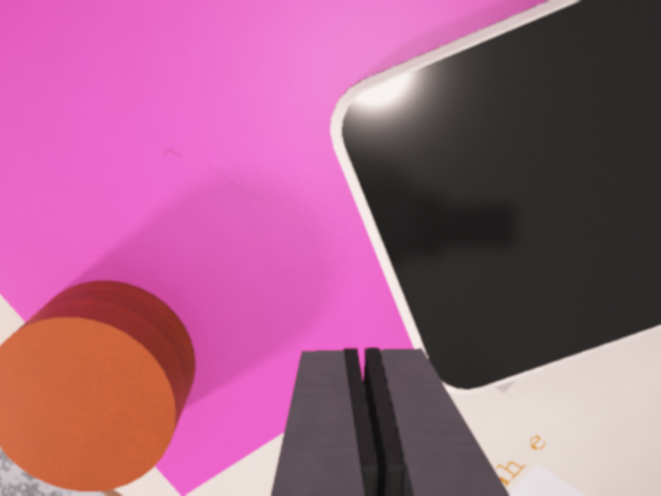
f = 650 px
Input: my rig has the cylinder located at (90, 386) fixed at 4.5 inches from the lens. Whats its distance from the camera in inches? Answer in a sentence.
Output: It's 4.5 inches.
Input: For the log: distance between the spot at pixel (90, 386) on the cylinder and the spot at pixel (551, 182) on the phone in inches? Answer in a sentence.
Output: It comes to 3.5 inches.
